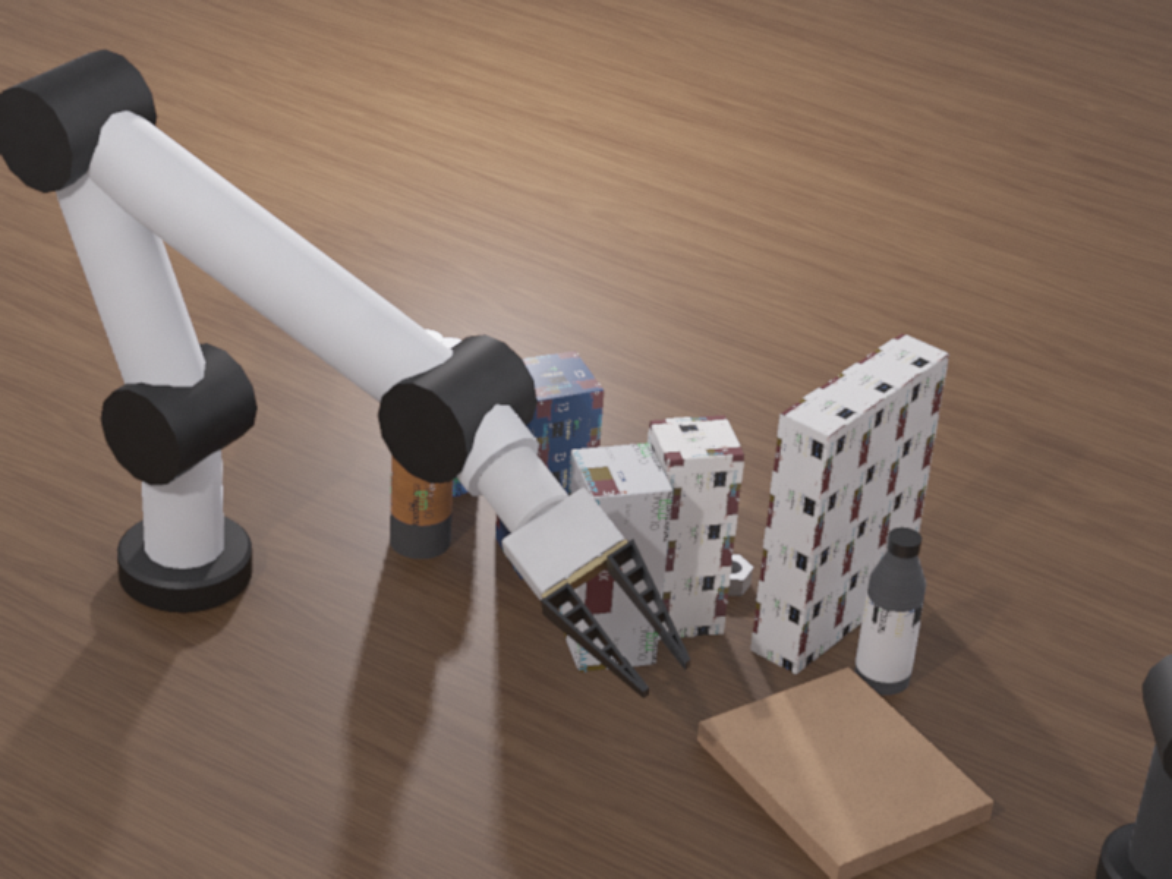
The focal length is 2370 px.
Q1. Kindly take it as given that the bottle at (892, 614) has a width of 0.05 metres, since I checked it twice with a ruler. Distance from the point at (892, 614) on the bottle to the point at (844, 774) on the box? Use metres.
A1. 0.16

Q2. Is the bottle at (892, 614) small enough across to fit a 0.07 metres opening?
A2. Yes

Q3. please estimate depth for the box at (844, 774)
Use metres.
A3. 2.01

